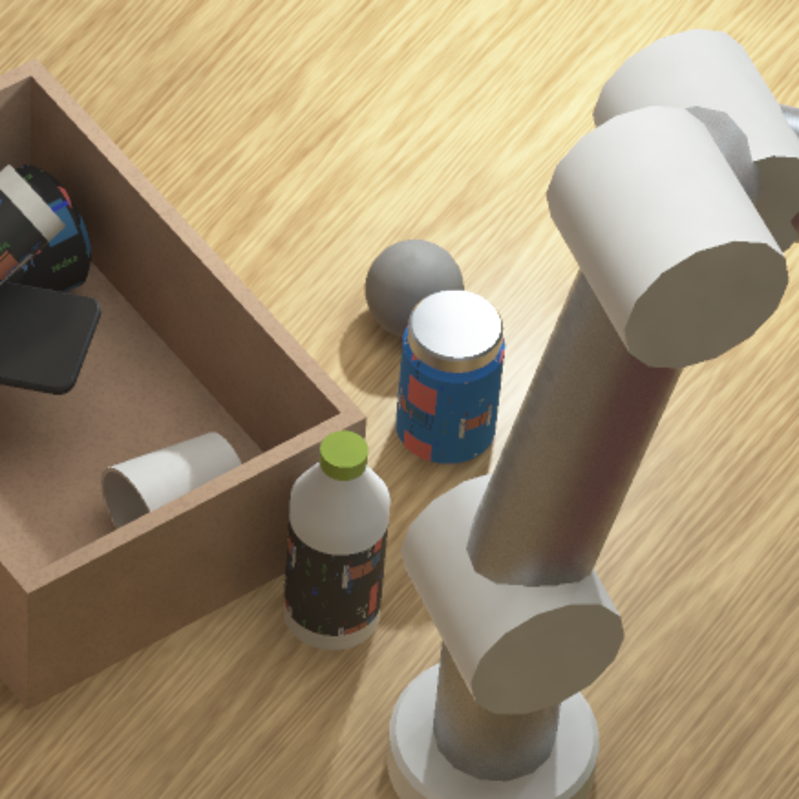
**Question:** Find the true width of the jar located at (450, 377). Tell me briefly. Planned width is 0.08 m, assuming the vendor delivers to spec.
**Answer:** 0.06 m wide.

